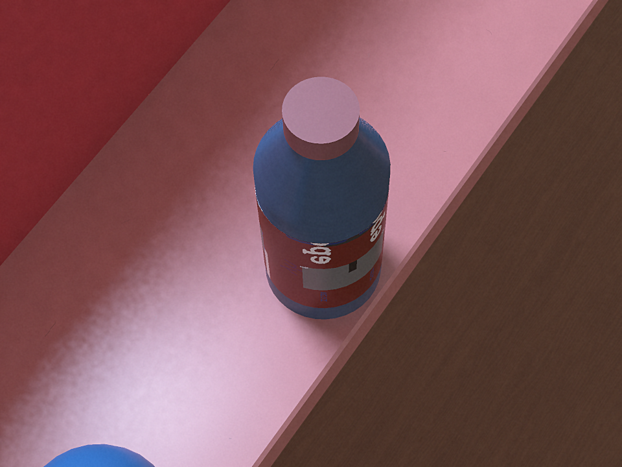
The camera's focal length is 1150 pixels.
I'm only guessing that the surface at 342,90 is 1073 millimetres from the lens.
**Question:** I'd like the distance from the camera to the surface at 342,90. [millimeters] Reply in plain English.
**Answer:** The surface at 342,90 sits about 448 millimetres away.

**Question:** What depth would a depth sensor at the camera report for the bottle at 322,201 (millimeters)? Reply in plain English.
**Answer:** Roughly 465 millimetres.

